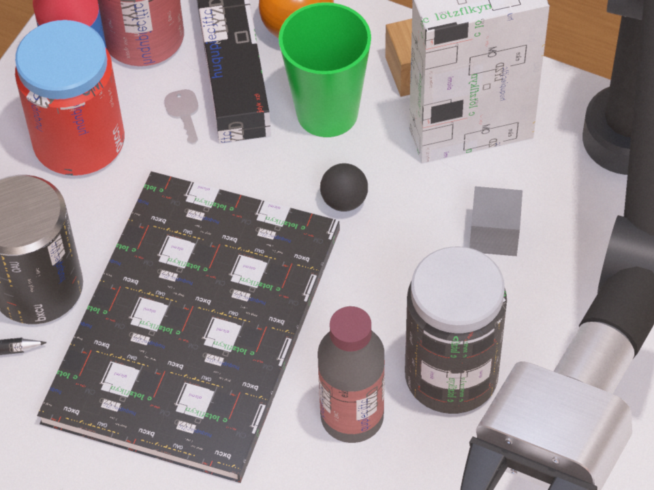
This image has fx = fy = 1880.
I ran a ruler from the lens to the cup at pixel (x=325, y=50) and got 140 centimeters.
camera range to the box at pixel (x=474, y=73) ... 132 centimeters.
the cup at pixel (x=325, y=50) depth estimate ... 140 centimeters.
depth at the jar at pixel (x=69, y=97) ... 132 centimeters.
